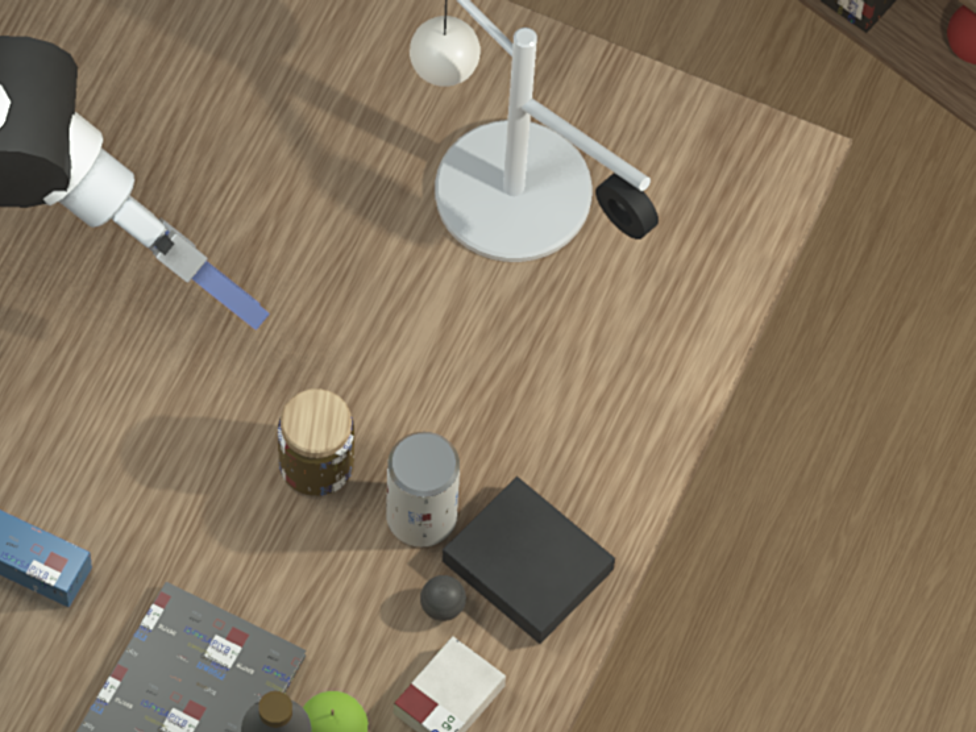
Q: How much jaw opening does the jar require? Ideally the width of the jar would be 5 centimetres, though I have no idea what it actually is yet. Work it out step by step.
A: Depth ≈ 417.7 cm
Endpoints: (278, 442), (353, 442)
Size in pixels = 353 − 278 = 75 px
Focal length ≈ 4520 px
Actual size = depth × size in pixels / focal length = 417.7 × 75 / 4520 = 6.9 cm
